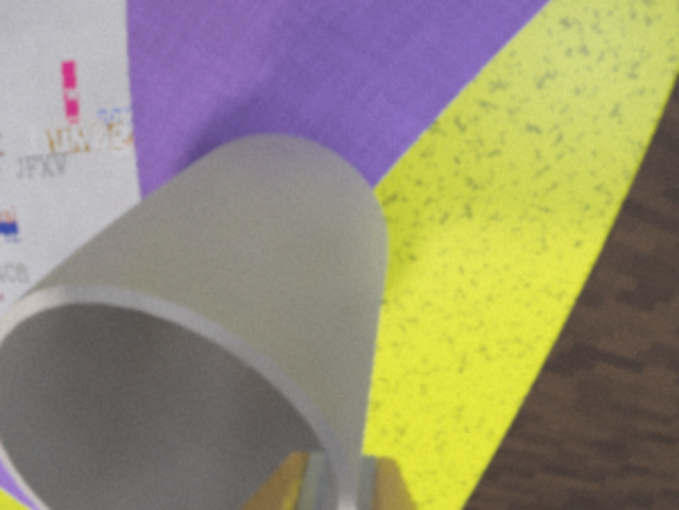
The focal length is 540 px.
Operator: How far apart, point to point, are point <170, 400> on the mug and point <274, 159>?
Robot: 0.078 m.
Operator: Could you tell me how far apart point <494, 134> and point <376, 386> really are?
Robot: 0.107 m.
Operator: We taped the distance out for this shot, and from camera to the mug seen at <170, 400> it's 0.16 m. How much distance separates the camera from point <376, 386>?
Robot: 0.214 m.
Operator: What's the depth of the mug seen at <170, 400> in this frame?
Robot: 0.16 m.
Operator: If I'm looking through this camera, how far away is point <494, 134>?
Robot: 0.168 m.
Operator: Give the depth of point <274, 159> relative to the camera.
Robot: 0.148 m.
